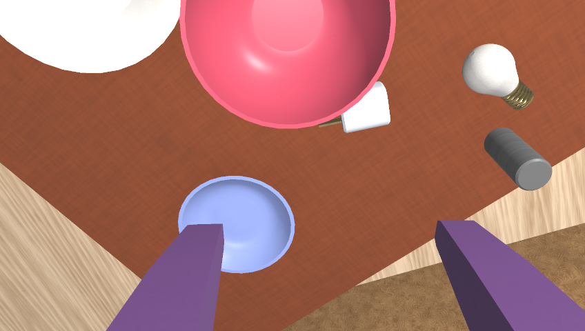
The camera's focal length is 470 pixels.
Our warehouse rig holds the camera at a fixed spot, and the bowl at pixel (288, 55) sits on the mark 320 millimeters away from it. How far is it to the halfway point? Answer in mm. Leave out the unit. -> 160
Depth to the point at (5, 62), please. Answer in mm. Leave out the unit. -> 324
